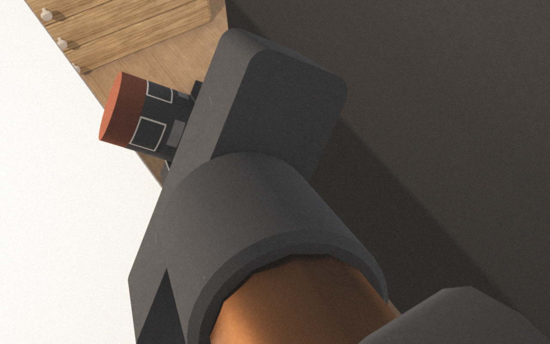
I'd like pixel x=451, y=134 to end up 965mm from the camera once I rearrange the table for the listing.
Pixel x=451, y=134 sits 810mm from the camera.
